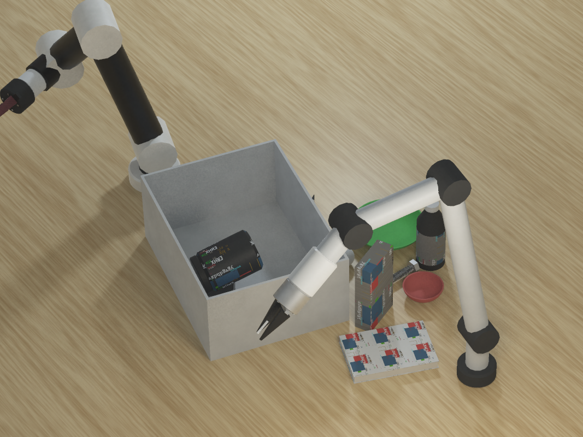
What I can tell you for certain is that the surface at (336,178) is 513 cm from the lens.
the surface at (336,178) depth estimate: 513 cm
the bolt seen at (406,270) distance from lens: 489 cm
